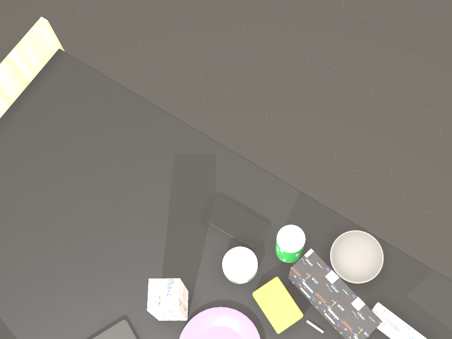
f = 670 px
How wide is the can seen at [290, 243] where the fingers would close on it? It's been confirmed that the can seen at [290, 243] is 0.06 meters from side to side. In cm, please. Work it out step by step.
Physical span = 6.0 cm (from the question)
No estimate is needed, so the answer is 6.0 cm.
